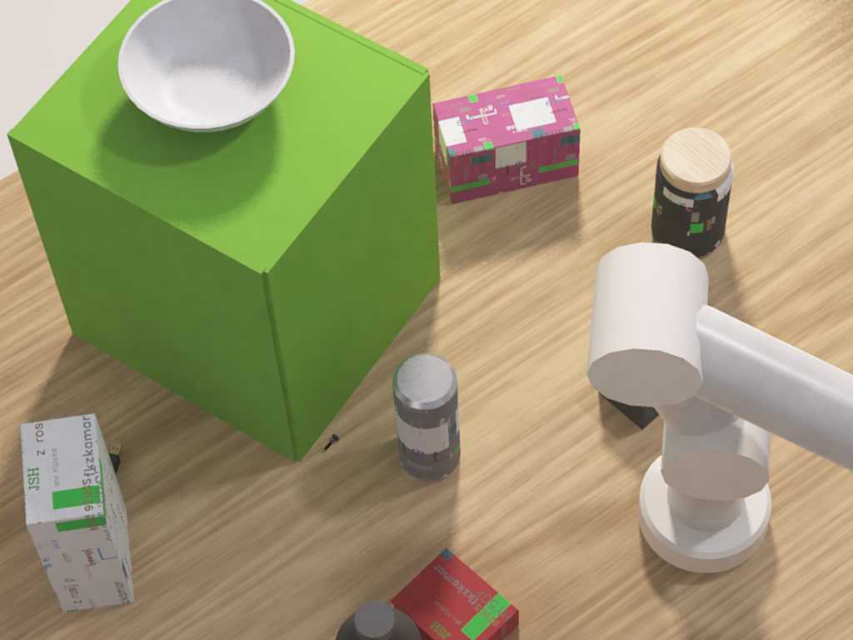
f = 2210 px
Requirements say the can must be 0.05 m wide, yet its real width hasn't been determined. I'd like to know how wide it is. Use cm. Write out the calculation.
Depth ≈ 181.7 cm
Opposite edges: (395, 418), (458, 415)
Apparent size = √((458 - 395)² + (418 - 415)²) = 63 px
True size = depth · apparent size / focal length = 181.7 · 63 / 2210 = 5.2 cm
